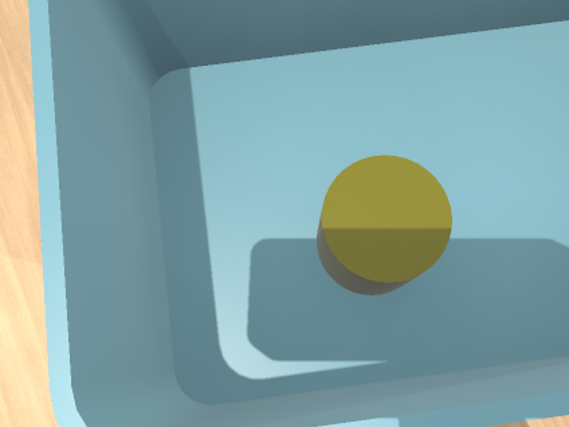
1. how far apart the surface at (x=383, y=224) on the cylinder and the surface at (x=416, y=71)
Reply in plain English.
The vector from the surface at (x=383, y=224) on the cylinder to the surface at (x=416, y=71) has a length of 5.4 cm.
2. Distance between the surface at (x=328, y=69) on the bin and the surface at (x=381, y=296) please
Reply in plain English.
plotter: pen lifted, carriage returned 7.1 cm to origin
Between the surface at (x=328, y=69) on the bin and the surface at (x=381, y=296), the distance is 5.8 cm.
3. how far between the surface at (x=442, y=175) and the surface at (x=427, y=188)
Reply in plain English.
The distance from the surface at (x=442, y=175) to the surface at (x=427, y=188) is 3 cm.
